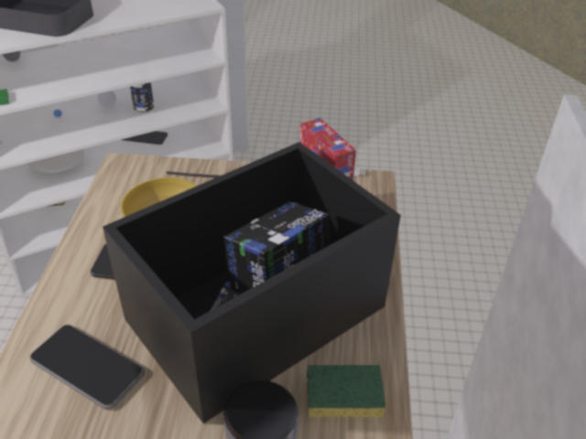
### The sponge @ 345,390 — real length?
9.1 cm

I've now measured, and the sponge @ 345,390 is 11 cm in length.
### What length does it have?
11 cm

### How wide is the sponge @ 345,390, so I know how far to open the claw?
7.4 cm

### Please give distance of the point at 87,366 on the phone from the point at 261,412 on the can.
28.7 cm

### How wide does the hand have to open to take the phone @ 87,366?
8.4 cm

